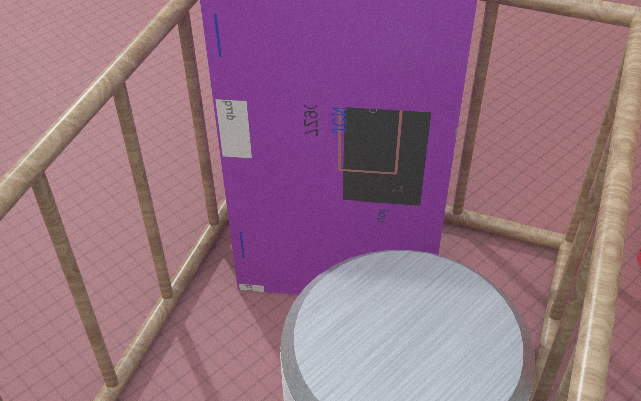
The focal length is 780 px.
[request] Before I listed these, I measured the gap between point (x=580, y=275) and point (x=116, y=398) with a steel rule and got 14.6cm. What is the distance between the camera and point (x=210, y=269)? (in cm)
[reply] 28.9
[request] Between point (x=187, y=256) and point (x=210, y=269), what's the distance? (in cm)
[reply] 1
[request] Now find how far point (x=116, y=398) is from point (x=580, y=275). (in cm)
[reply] 14.6
